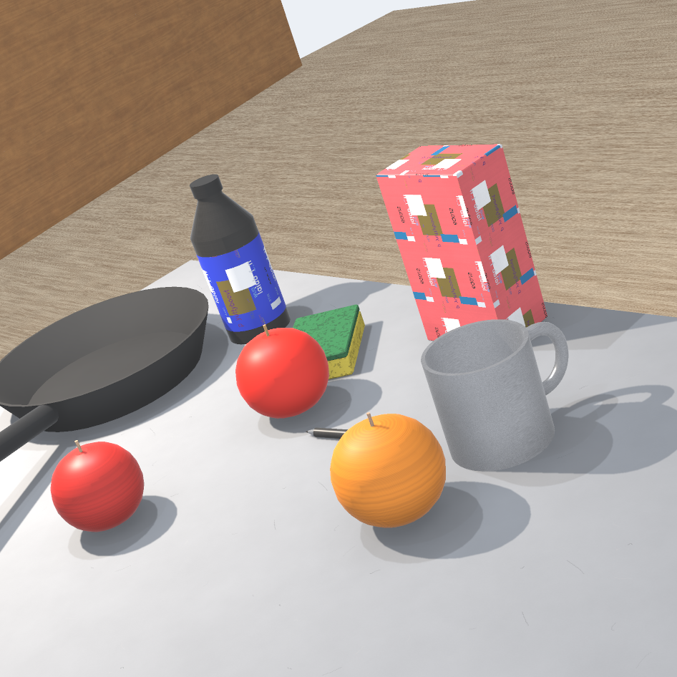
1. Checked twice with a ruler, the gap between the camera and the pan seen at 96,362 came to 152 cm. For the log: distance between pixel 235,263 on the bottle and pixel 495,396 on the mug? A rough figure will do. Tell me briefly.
49 cm
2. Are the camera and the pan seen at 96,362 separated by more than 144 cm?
yes
